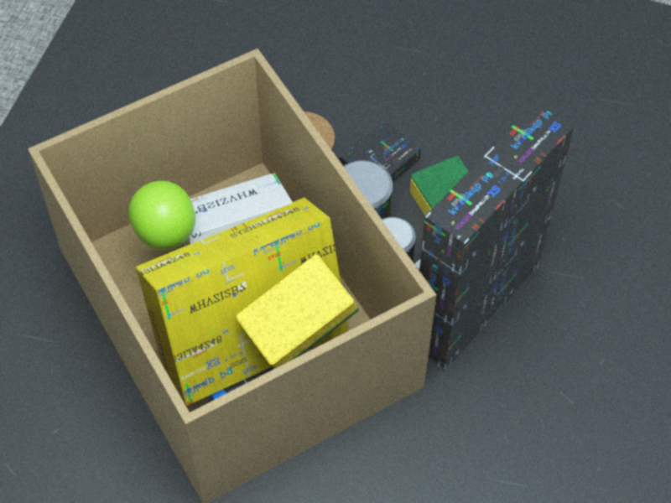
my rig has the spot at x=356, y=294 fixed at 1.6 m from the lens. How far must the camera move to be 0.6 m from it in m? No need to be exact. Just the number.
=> 1
